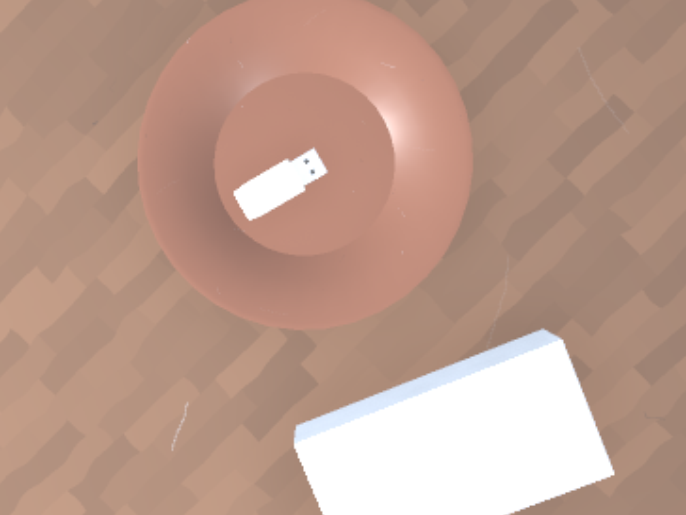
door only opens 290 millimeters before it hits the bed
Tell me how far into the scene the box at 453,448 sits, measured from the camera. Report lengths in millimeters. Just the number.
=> 346
